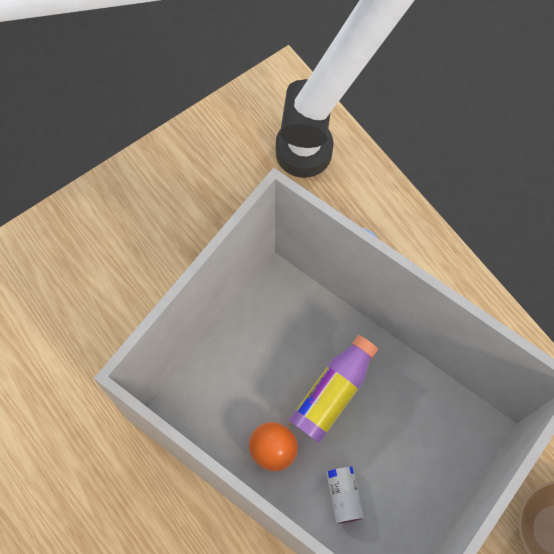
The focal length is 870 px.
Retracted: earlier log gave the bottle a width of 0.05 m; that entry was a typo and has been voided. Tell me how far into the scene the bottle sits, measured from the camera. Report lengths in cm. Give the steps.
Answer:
True span ≈ 4.4 cm
Edge pixels: (321, 375), (351, 397)
Span in the image = sqrt((351 - 321)^2 + (397 - 375)^2) = 37 px
Distance = focal length * true span / span in the image = 870 * 4.4 / 37 = 103.5 cm
